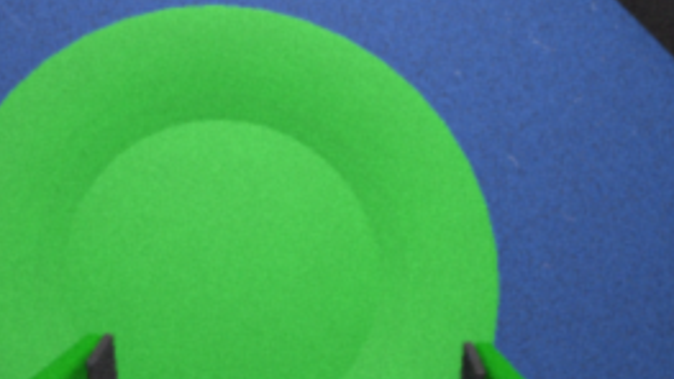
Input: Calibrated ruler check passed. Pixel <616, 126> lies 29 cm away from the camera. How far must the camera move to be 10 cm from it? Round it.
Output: 19 cm.
